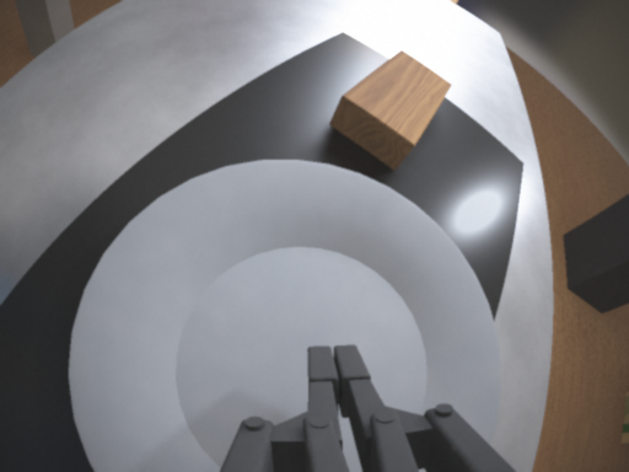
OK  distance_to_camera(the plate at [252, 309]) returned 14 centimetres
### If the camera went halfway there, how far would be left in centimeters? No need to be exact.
7

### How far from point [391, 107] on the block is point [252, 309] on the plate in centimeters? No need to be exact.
15

